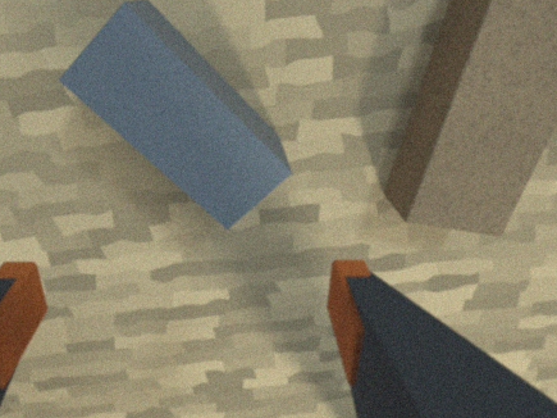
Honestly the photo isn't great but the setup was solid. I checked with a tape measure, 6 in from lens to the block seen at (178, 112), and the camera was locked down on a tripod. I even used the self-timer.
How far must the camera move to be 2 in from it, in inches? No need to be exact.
4 in

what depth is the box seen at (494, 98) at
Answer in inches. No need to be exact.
7 in

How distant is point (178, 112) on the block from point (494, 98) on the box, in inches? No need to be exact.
5 in

